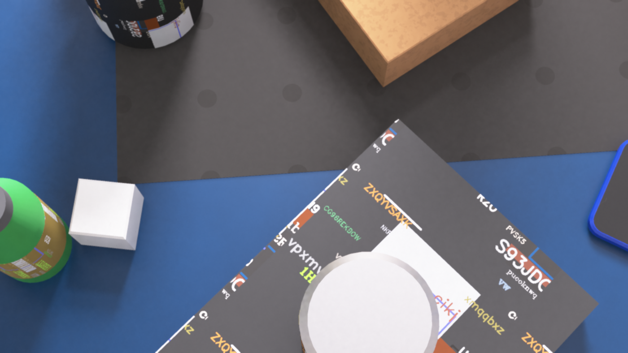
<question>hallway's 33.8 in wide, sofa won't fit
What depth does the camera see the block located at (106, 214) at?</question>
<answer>~22.4 in.</answer>
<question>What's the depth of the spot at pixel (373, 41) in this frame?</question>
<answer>~23.3 in.</answer>
